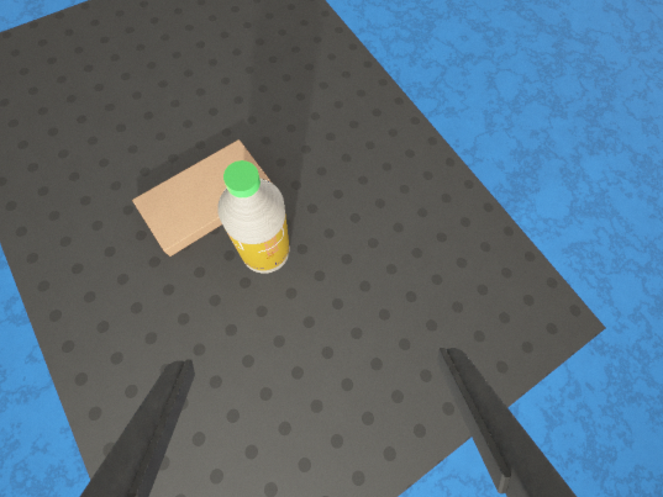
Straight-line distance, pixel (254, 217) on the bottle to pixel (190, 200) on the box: 20.1 centimeters.
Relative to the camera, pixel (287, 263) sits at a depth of 50.8 centimeters.
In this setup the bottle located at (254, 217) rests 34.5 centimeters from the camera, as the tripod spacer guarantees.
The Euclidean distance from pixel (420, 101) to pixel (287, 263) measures 145.8 centimeters.
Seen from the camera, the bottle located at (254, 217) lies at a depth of 34.5 centimeters.
